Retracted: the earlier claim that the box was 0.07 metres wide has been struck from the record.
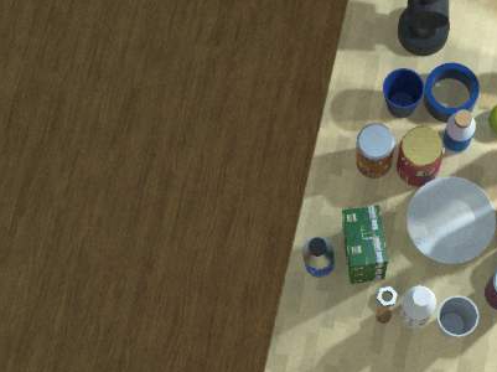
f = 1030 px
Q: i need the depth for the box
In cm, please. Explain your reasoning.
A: Physical span ≈ 6.6 cm
Opposite edges: (344, 247), (383, 241)
Apparent span = √((383 - 344)² + (247 - 241)²) = 39 px
Distance = focal length · physical span / apparent span = 1030 · 6.6 / 39 = 174.3 cm
